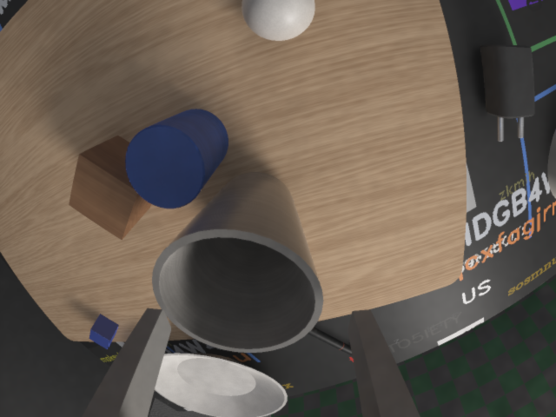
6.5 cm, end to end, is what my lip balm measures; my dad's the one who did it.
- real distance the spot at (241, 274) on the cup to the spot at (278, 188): 5.2 cm
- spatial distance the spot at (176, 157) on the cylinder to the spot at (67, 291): 23.7 cm
